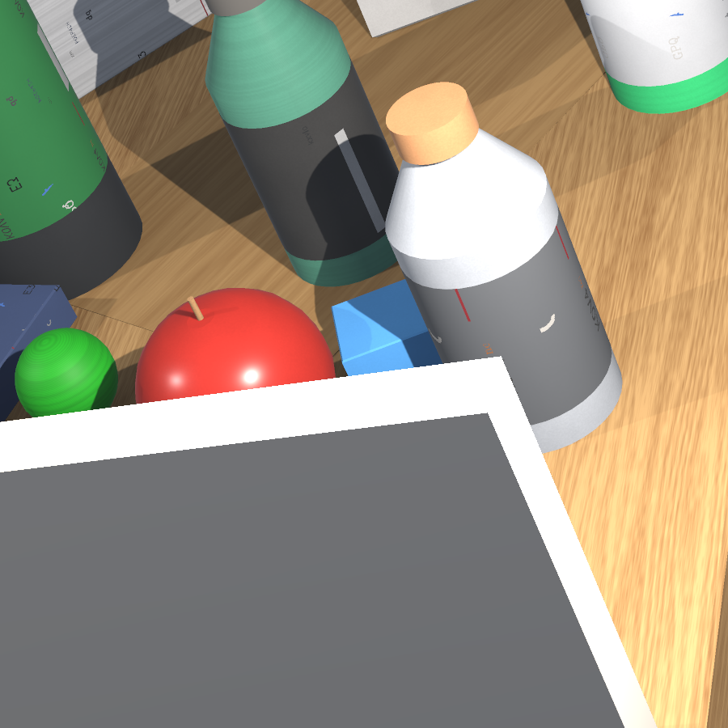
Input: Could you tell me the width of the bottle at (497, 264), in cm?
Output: 6 cm
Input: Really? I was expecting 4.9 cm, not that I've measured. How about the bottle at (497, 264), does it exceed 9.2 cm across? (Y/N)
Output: N
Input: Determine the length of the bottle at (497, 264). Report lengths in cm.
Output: 14.8 cm
